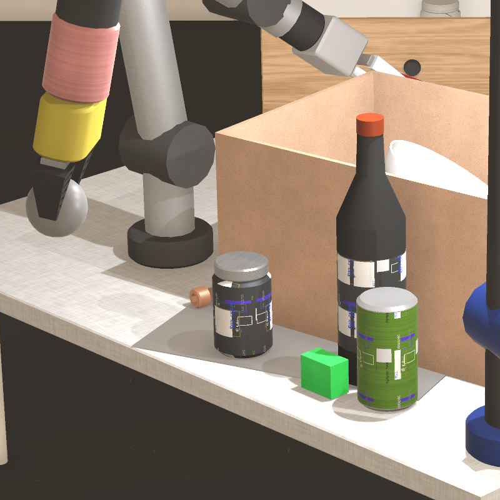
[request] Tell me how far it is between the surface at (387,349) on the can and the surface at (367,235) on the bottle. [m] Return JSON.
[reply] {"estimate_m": 0.13}
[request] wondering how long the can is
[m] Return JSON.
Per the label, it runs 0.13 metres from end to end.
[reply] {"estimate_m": 0.13}
